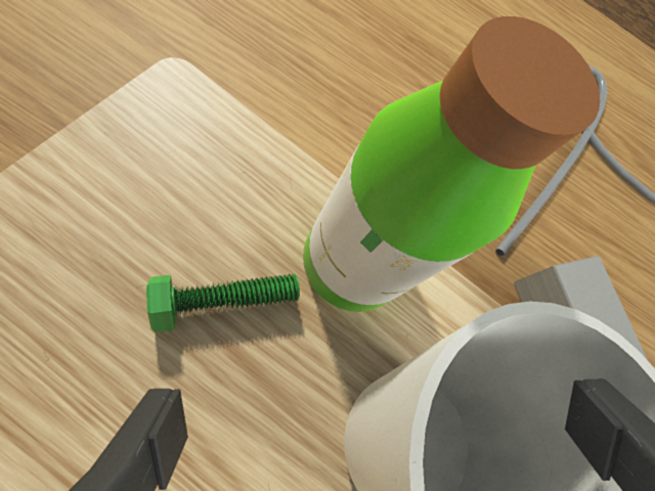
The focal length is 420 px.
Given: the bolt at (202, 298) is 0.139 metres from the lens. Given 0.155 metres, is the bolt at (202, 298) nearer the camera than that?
Yes
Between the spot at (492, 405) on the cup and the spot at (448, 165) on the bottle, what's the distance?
0.094 metres
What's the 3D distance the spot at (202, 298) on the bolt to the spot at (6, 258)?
0.066 metres
